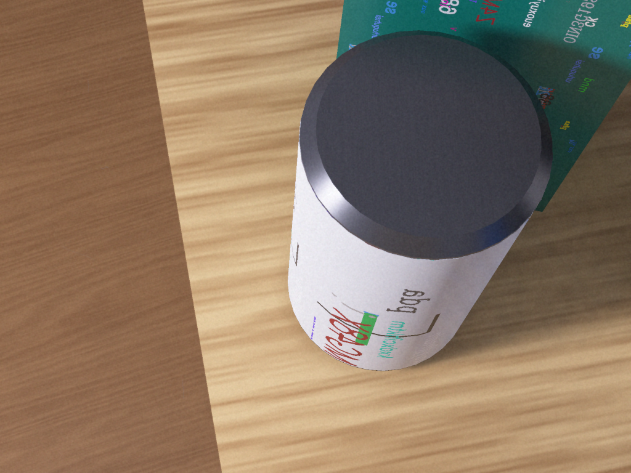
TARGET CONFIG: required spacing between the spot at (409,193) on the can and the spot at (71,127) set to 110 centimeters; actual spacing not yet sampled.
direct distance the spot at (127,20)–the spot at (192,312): 36.9 centimeters.
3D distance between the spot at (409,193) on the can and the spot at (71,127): 94.2 centimeters.
